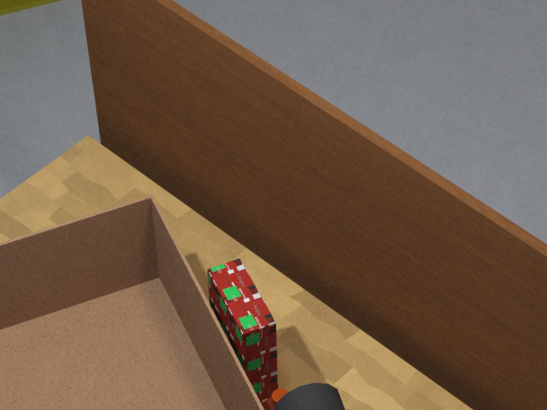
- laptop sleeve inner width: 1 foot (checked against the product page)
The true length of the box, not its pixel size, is 0.7 feet.
